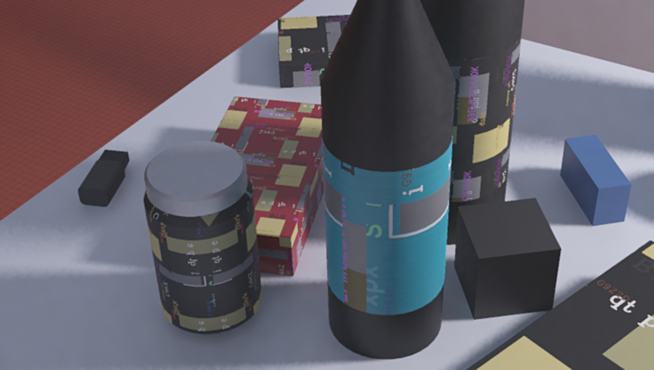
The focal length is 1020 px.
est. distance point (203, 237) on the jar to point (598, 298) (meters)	0.252
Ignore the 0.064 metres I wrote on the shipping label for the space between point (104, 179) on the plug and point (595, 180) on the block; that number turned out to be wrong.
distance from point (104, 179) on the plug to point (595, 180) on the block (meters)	0.371
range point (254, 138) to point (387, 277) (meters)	0.225
